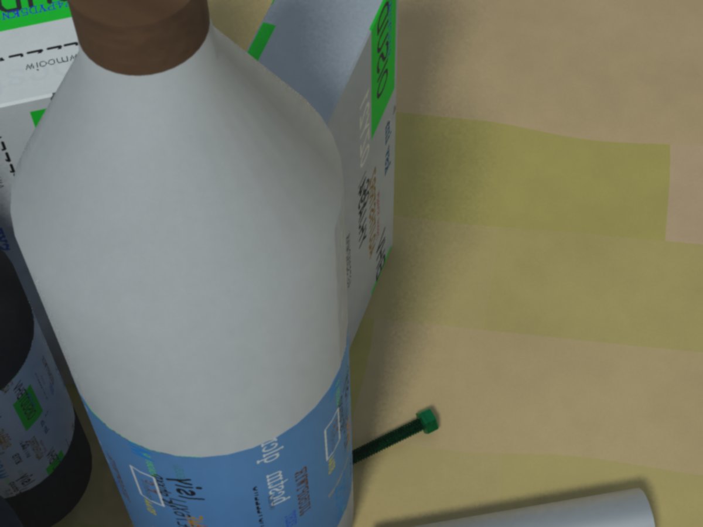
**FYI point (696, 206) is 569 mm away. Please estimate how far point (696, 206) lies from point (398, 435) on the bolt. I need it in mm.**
Around 166 mm.

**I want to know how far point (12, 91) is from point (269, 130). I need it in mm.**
Around 124 mm.

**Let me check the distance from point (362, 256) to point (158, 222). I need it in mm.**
Around 221 mm.

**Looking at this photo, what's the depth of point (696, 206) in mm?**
569 mm.

